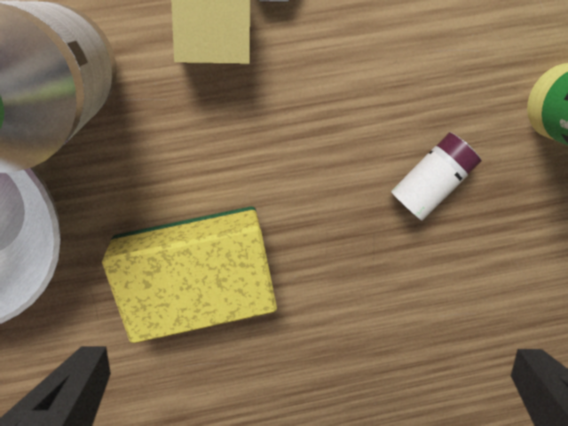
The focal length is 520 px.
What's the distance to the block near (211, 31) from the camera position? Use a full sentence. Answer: The z-distance from the camera to the block near (211, 31) is 24.7 cm.
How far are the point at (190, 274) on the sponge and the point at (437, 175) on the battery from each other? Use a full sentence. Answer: Between the point at (190, 274) on the sponge and the point at (437, 175) on the battery, the distance is 15.4 cm.
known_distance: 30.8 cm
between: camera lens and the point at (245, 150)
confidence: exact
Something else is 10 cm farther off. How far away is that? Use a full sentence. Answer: Going by the figure you gave, it's 40.8 cm.
